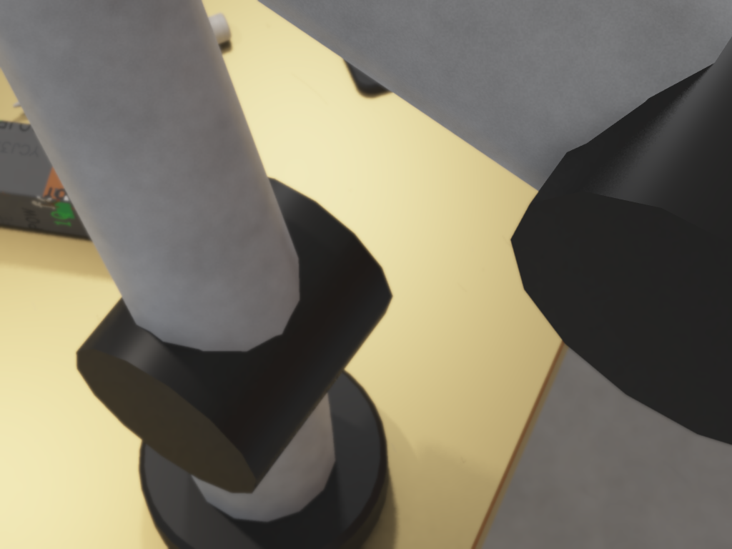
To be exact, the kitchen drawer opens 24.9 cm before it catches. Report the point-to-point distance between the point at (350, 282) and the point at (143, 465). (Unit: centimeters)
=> 21.4
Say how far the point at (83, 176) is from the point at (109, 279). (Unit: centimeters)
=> 38.4
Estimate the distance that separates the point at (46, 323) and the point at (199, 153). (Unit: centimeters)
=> 39.3
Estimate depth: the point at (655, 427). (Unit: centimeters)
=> 184
